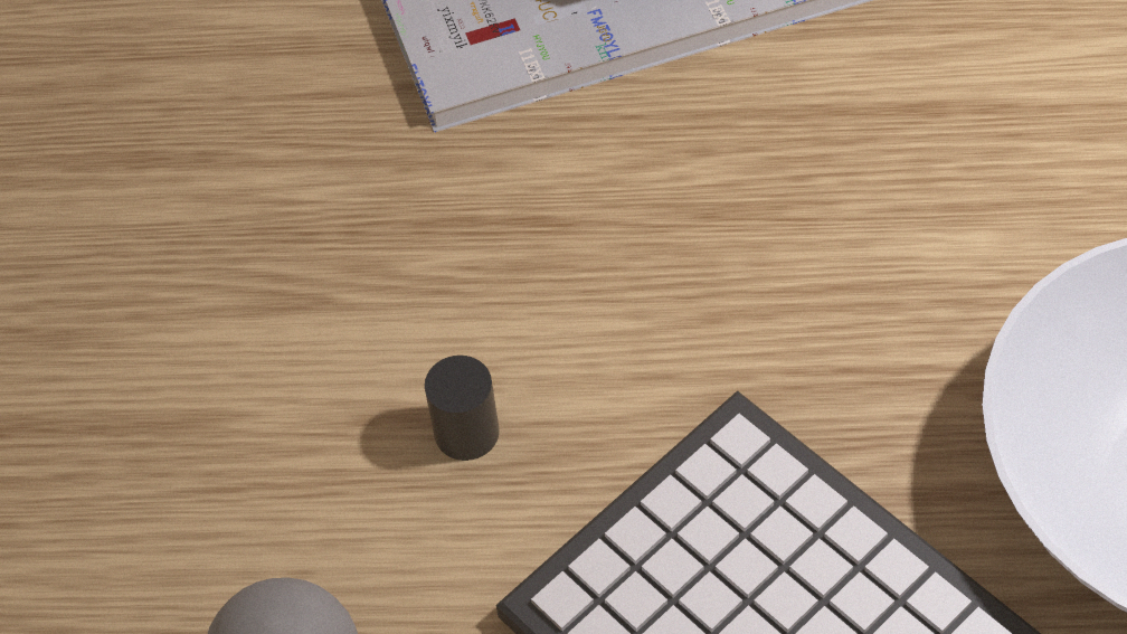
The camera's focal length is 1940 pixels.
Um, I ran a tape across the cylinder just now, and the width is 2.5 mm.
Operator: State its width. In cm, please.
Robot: It looks closer to 2.5 cm, so I'd double-check that 2.5 mm.
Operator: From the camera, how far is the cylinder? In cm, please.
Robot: approx. 74.3 cm
